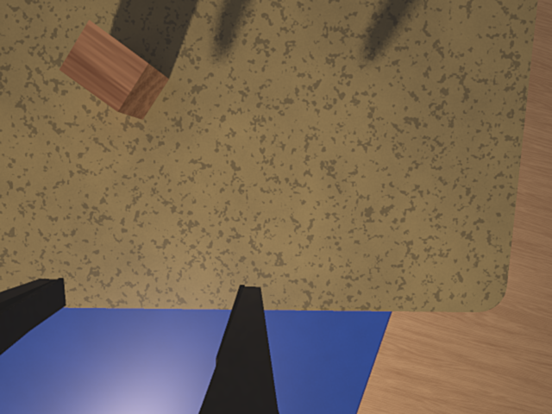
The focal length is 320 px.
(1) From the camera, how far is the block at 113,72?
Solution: Around 148 mm.
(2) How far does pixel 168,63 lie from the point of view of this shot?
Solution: 173 mm or so.
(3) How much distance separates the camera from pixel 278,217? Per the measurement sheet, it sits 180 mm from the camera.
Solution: 180 mm, as you mentioned.
